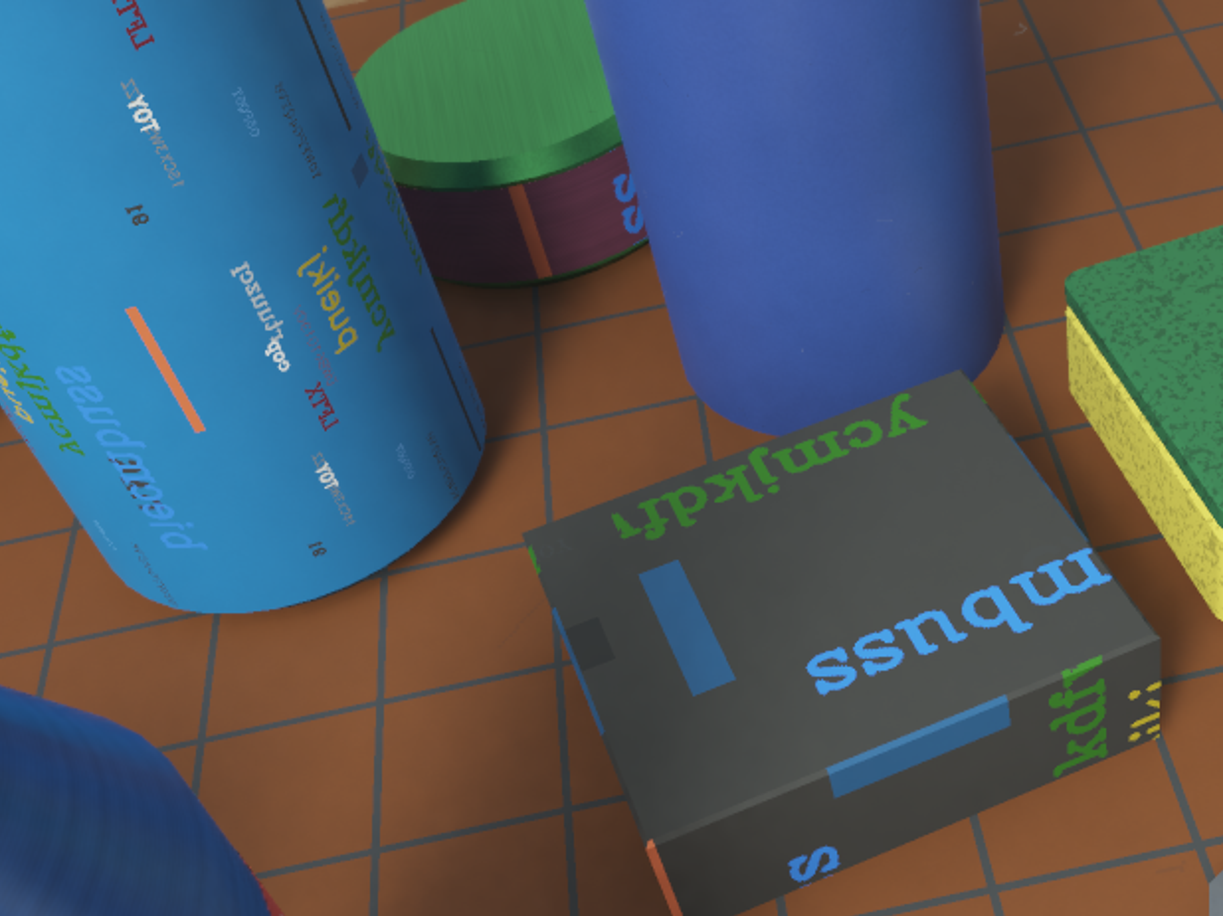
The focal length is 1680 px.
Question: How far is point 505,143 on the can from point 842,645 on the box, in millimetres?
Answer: about 168 millimetres

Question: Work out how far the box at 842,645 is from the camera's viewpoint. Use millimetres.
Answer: about 274 millimetres

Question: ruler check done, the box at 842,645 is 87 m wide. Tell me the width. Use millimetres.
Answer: It looks closer to 87 millimetres, so I'd double-check that 87 m.

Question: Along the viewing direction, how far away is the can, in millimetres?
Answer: about 374 millimetres

